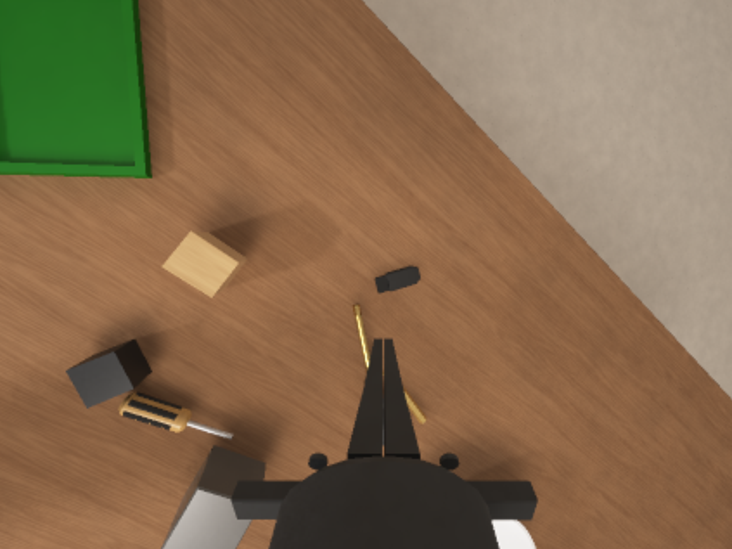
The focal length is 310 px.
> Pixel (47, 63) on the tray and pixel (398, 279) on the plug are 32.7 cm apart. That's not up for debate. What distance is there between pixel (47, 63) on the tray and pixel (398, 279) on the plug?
32.7 cm
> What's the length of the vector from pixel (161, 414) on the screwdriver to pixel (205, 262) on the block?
around 13.8 cm
